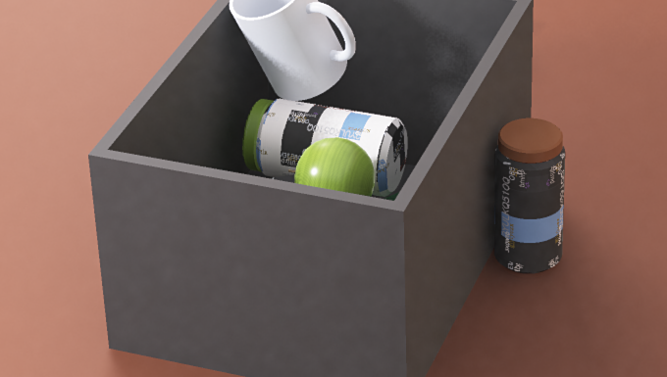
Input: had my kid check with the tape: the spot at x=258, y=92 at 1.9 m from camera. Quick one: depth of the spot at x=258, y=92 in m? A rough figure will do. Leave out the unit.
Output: 1.9
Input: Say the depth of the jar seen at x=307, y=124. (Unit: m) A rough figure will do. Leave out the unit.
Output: 1.8
